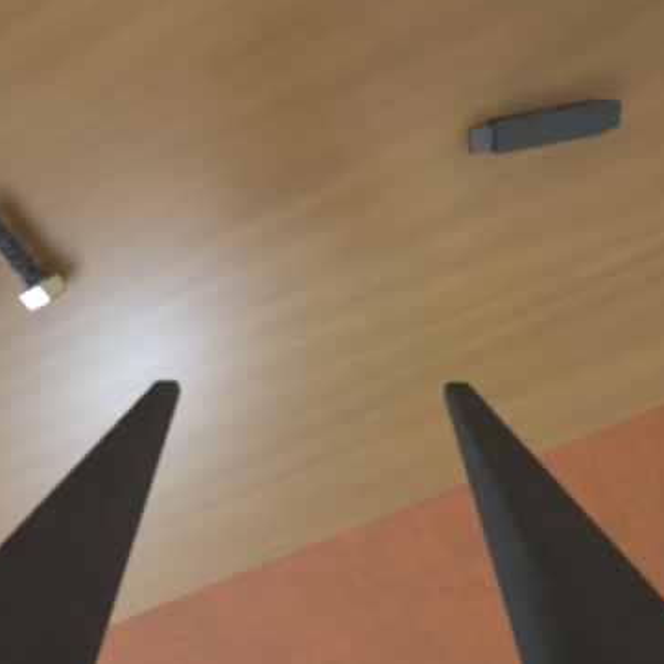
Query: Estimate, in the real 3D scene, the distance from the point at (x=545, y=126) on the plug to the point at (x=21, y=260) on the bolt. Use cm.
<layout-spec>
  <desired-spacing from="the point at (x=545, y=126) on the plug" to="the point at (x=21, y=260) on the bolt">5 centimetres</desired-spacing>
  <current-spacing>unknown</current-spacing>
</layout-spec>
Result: 17 centimetres.
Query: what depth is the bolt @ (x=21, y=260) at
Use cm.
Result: 15 centimetres.
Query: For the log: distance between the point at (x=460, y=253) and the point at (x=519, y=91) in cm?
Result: 6 centimetres.
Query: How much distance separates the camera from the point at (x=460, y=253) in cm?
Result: 17 centimetres.
